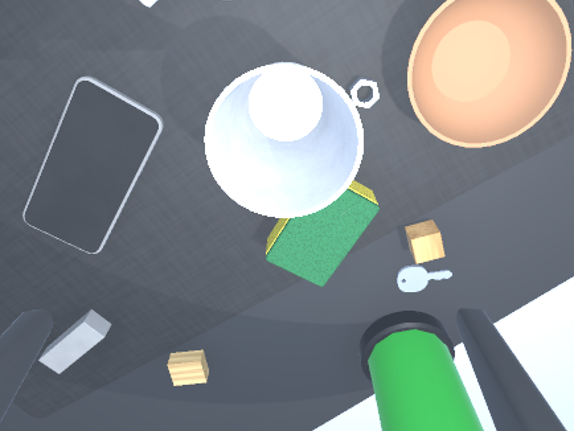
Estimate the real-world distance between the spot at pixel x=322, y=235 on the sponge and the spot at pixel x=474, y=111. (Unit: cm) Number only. 14.8
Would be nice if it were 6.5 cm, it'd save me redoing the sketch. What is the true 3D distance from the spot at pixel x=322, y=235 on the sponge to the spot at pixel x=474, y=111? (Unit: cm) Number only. 14.8
